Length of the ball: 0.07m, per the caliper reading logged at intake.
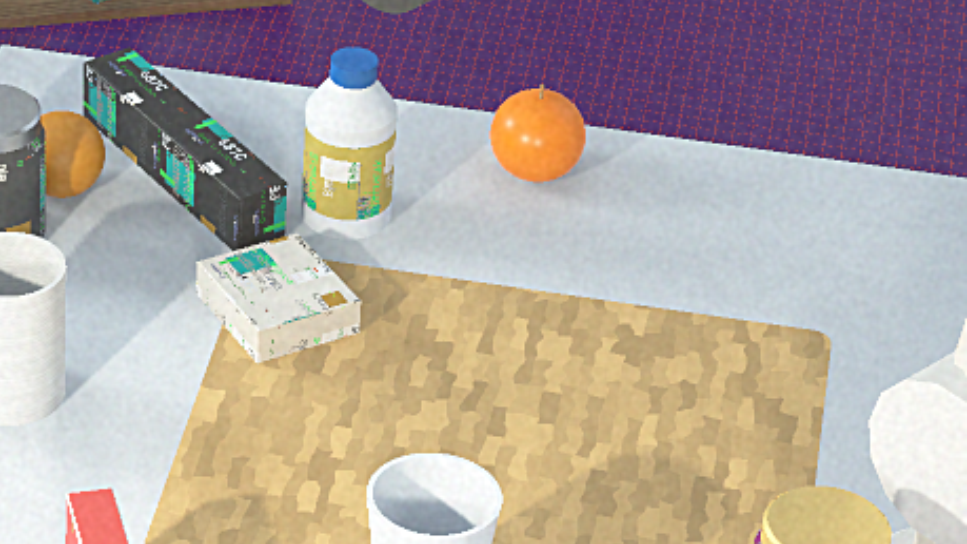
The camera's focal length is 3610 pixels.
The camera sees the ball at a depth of 3.06m.
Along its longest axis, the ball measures 0.07m.
